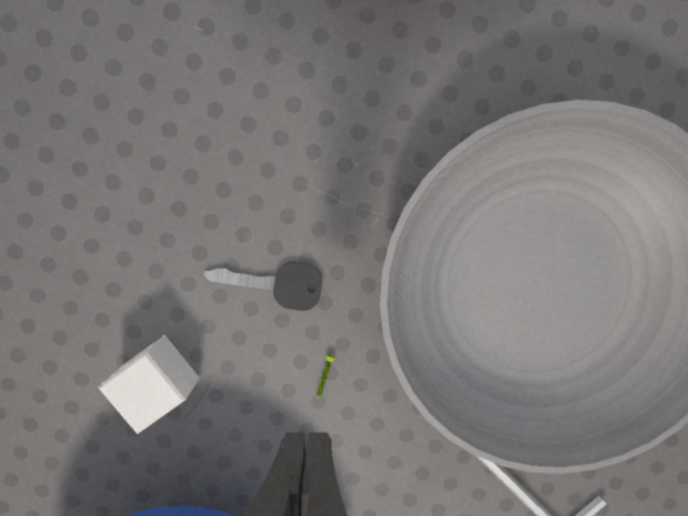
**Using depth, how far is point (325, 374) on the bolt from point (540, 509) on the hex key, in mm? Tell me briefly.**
Straight line: 135 millimetres.

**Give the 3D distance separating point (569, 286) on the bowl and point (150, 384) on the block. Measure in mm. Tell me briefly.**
Looks like 202 millimetres.

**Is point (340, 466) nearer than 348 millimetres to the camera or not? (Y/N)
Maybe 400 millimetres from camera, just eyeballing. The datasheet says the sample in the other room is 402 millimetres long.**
Y

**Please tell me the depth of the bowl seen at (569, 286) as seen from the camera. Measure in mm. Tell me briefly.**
It's roughly 242 millimetres from the lens.

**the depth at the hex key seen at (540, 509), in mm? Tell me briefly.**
I'd say 257 millimetres.

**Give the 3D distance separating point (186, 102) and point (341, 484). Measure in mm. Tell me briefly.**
They're about 206 millimetres apart.

